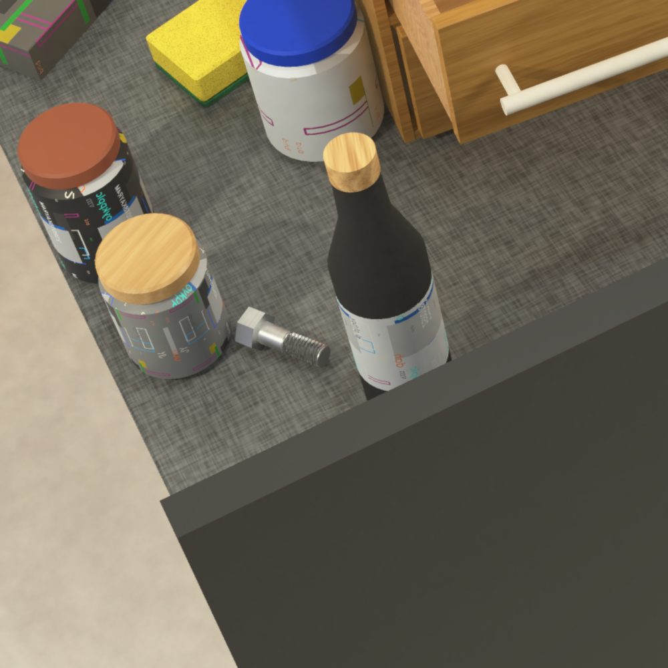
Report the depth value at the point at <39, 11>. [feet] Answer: 5.1
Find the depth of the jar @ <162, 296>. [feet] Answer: 4.2
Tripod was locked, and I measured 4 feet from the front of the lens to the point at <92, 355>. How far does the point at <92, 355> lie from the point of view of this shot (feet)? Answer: 4
